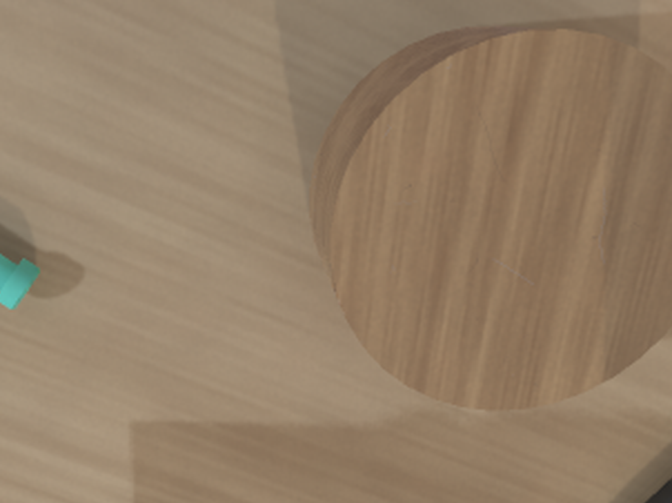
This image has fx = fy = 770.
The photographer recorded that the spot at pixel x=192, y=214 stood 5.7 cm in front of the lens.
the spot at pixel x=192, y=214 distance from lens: 5.7 cm.
